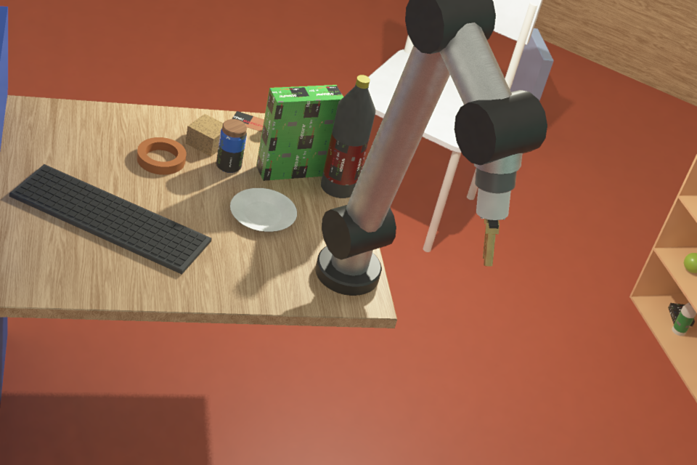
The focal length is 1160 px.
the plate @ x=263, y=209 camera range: 9 feet
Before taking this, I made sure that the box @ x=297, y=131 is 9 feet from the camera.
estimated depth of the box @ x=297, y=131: 9 feet
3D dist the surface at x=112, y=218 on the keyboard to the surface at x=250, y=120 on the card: 2 feet
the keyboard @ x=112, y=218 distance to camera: 8 feet
